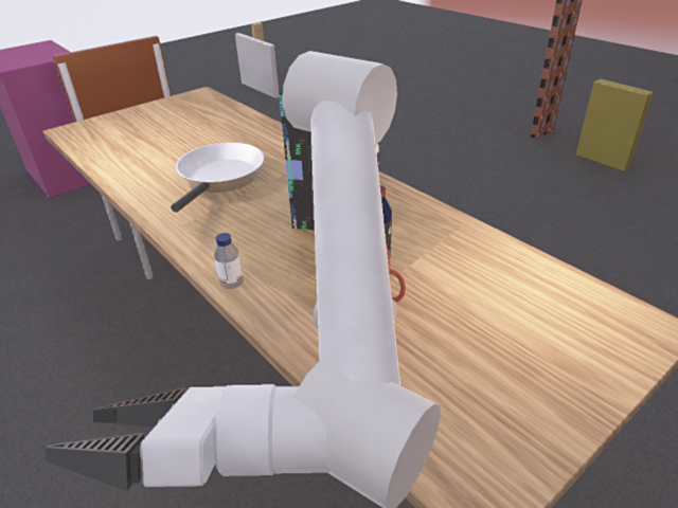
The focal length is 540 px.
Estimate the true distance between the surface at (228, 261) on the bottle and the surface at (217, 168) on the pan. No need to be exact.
55 centimeters
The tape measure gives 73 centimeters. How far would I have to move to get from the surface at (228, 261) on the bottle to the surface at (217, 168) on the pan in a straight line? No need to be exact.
73 centimeters
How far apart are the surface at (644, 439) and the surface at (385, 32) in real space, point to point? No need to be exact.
628 centimeters
